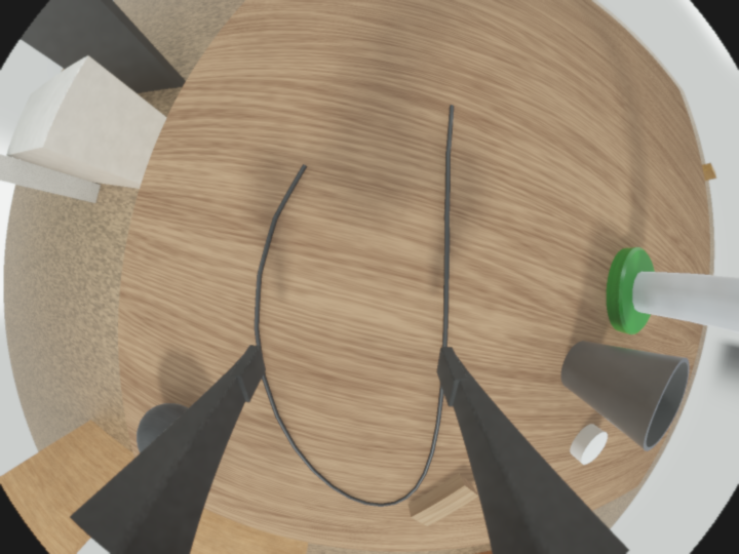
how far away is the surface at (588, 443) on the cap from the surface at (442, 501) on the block roughly 16.6 cm
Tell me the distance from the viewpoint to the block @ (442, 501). roughly 16.3 cm
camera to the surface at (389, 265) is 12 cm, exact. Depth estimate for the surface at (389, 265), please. 12 cm
